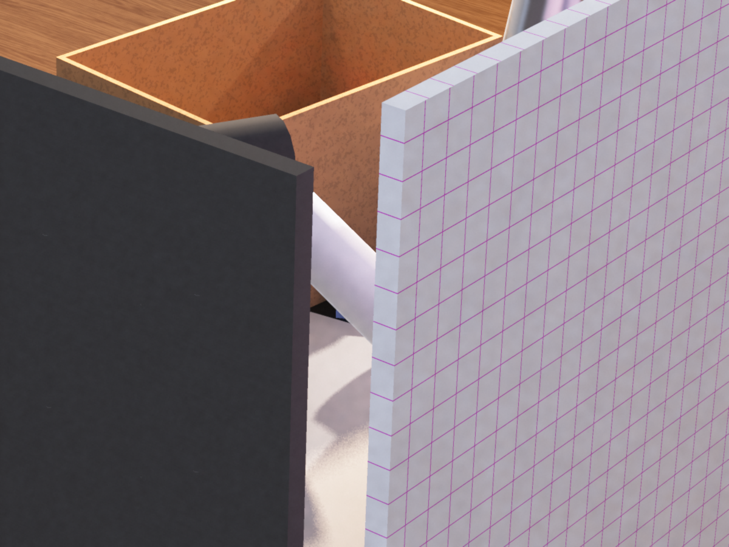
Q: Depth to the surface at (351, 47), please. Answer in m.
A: 3.05 m
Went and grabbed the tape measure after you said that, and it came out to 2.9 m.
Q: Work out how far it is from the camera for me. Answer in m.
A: 2.9 m
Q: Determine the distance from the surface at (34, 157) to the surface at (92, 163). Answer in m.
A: 0.06 m
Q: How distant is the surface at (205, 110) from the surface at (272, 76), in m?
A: 0.09 m
